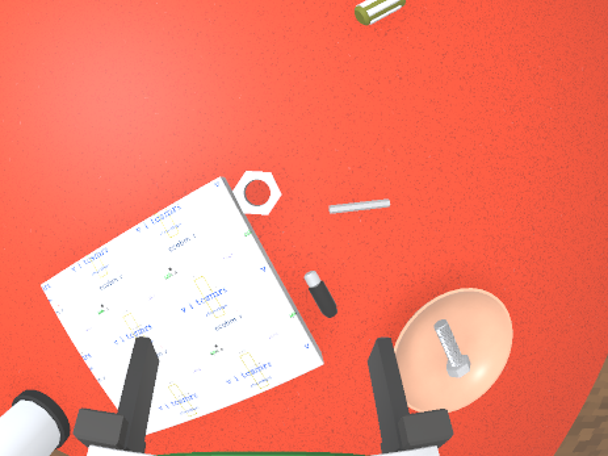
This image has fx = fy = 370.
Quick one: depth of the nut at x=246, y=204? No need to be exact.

0.33 metres

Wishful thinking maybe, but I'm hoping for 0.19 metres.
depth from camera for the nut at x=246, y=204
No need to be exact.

0.33 metres

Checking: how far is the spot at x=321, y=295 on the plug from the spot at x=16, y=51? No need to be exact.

0.45 metres

